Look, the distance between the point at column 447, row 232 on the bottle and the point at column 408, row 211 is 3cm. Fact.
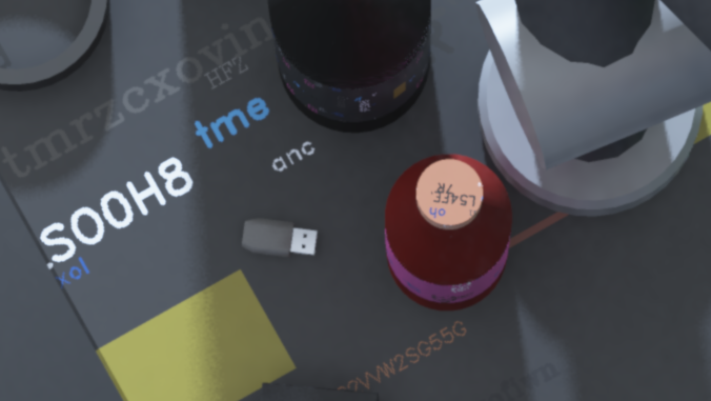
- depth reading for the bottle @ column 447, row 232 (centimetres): 187
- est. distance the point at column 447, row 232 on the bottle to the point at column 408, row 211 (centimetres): 3
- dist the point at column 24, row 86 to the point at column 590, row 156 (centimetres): 21
